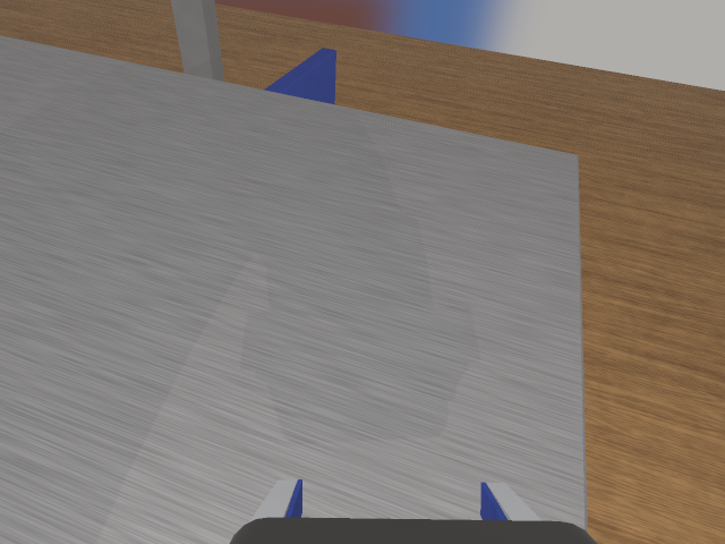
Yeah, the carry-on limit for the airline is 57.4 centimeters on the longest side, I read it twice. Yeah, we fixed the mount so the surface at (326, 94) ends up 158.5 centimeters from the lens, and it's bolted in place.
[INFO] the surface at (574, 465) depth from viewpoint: 17.7 centimeters
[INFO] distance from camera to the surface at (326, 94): 158.5 centimeters
